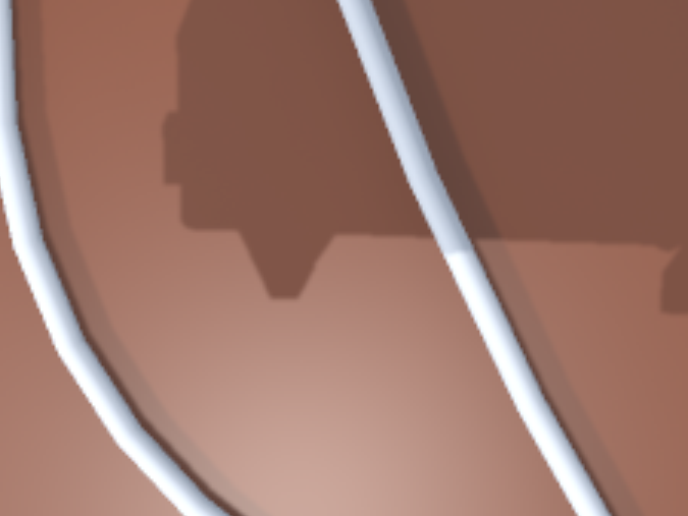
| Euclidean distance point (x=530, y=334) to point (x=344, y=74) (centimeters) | 5.7 |
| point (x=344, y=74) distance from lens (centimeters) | 21.7 |
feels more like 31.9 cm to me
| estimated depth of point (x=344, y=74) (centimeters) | 21.7 |
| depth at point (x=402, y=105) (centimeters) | 21.1 |
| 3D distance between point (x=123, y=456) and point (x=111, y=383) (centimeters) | 1.5 |
